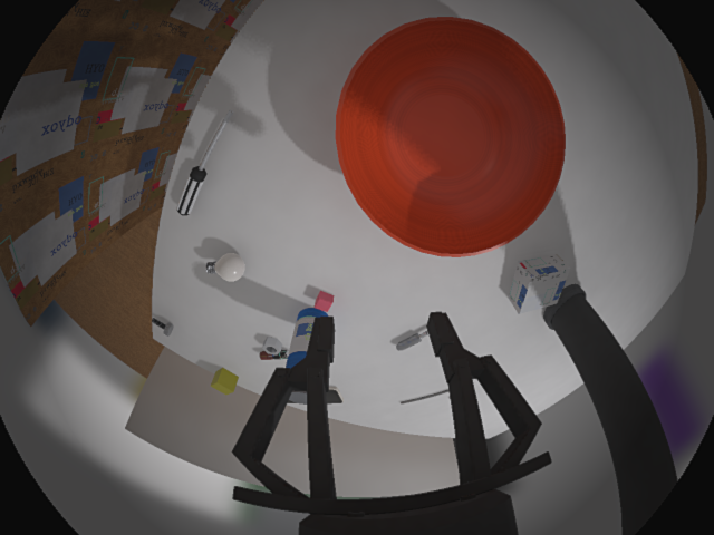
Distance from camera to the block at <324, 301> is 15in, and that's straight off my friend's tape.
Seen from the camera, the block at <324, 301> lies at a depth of 15in.
